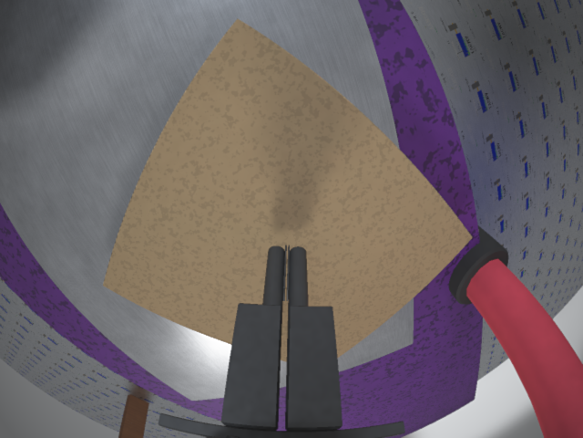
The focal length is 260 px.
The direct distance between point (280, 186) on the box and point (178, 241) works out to 0.078 m.
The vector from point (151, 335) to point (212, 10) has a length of 0.318 m.
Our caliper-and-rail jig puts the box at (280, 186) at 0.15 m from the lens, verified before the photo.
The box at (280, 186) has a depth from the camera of 0.15 m.
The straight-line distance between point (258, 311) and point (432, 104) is 0.185 m.
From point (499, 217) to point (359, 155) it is 1.419 m.
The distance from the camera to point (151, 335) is 0.246 m.
